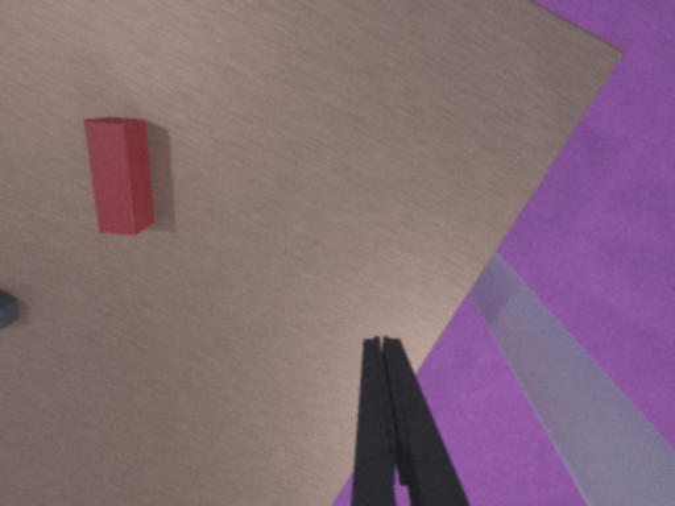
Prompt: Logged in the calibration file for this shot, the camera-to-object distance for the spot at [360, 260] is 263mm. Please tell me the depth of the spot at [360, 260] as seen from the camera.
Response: 263mm

